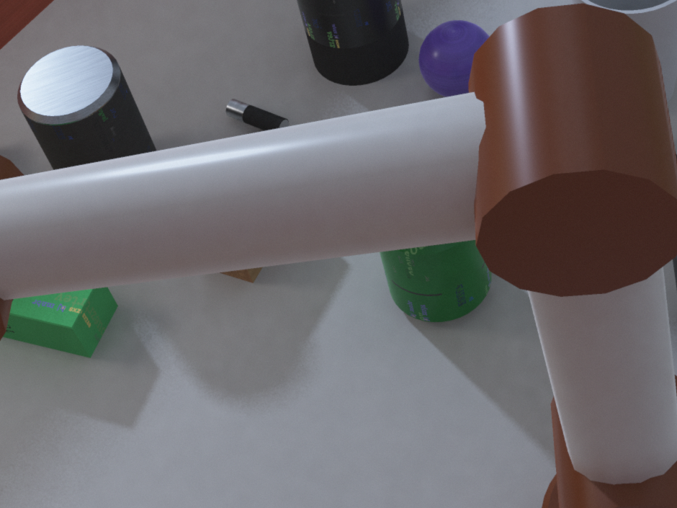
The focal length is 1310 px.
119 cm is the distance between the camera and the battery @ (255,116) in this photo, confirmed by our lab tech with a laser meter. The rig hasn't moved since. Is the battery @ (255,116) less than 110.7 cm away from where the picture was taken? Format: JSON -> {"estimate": false}
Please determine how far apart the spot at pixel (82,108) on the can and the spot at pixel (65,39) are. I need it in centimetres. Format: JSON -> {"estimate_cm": 28.4}
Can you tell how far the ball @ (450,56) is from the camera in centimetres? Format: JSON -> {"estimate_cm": 112.8}
